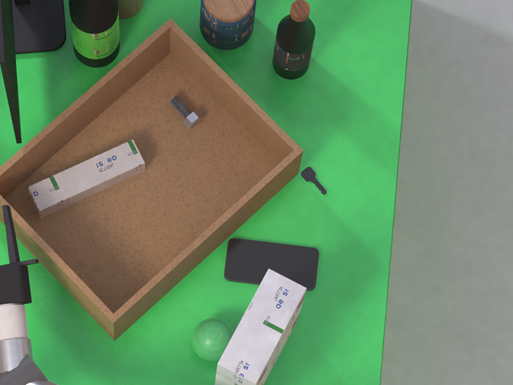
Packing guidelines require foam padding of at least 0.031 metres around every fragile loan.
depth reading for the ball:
3.1 metres.
